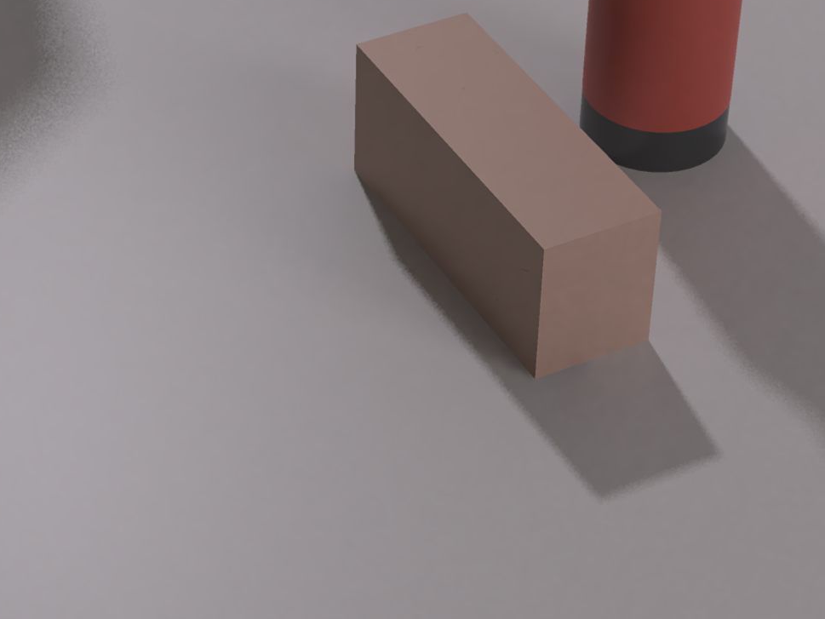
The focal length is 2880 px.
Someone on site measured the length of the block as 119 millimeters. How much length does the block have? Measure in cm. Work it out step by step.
True size ≈ 11.9 cm (as stated)
Answer: 11.9 cm
